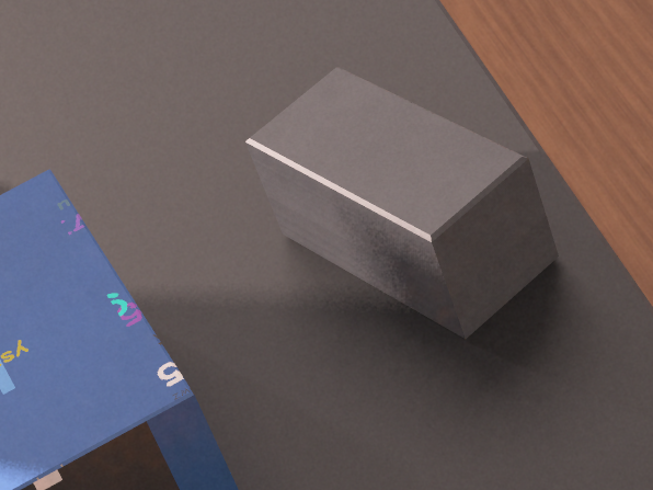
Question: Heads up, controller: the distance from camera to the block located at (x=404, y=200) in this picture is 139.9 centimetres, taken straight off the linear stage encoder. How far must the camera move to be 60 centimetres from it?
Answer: 79.9 centimetres.

